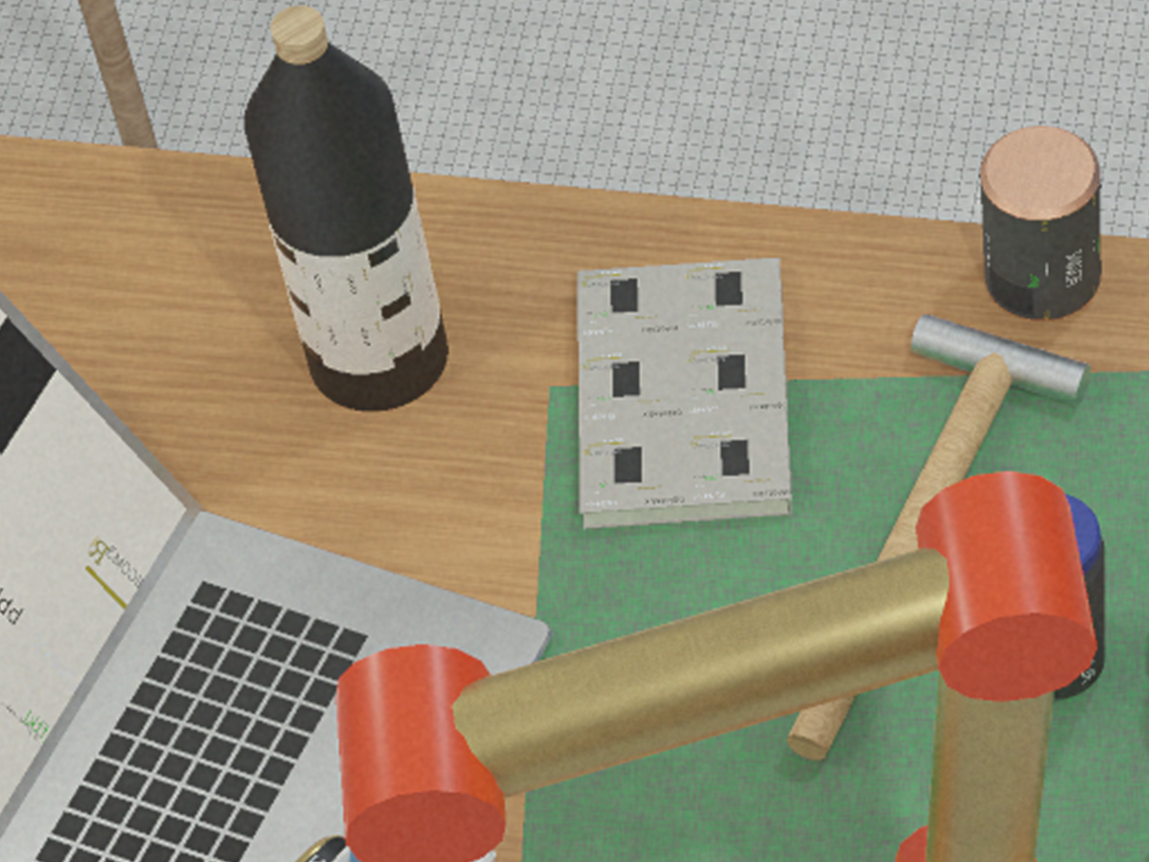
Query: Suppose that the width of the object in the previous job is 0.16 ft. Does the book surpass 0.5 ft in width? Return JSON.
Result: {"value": false}
